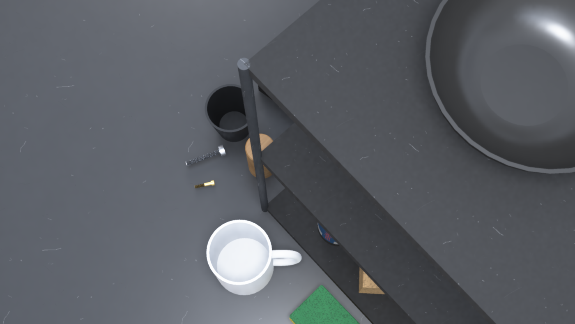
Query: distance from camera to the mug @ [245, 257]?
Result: 1.054 m.
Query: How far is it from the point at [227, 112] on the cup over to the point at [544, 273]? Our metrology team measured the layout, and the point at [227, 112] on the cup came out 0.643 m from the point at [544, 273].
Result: 0.643 m.
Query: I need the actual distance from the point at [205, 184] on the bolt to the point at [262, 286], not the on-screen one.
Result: 0.164 m.
